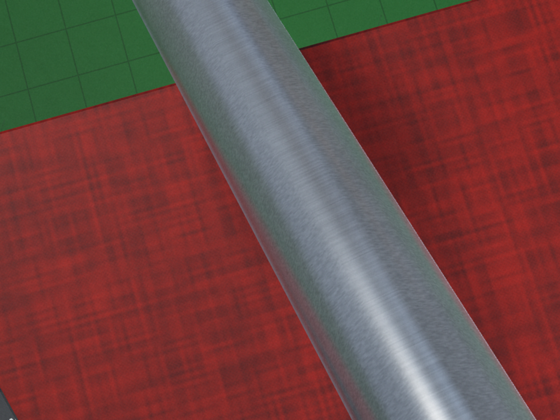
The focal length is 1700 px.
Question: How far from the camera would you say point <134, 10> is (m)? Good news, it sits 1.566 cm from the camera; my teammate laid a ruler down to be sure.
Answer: That 1.566 cm doesn't fit this picture. I'd estimate 1.566 m.

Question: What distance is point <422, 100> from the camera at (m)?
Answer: 0.841 m.

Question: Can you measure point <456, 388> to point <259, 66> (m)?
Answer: 0.161 m.

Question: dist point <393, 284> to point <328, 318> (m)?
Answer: 0.022 m.

